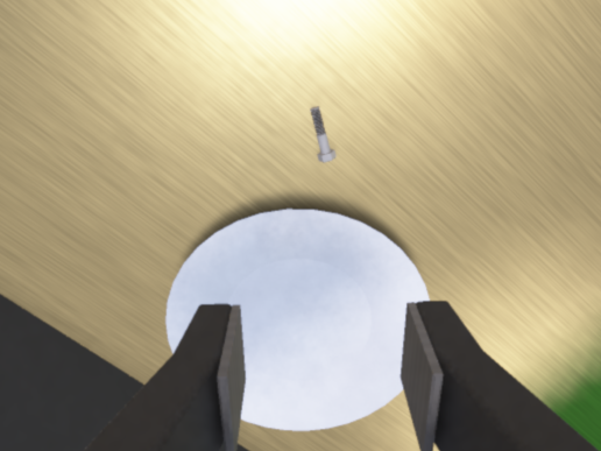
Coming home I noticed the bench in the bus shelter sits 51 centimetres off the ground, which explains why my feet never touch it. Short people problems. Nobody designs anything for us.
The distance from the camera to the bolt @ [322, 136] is 30 centimetres.
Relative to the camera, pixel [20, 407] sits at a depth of 60 centimetres.
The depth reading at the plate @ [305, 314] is 35 centimetres.
